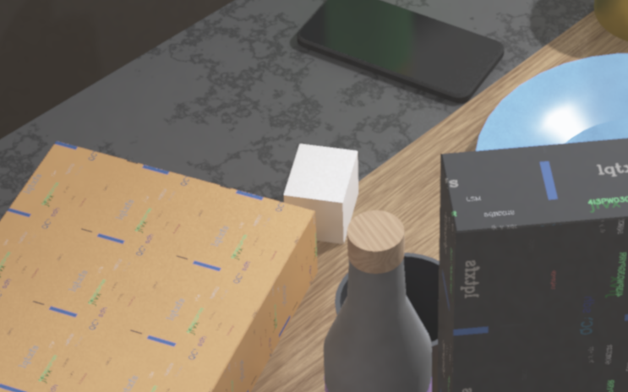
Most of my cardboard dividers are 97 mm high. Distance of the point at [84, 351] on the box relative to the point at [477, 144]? I get 347 mm.
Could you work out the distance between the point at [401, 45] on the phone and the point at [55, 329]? I get 388 mm.
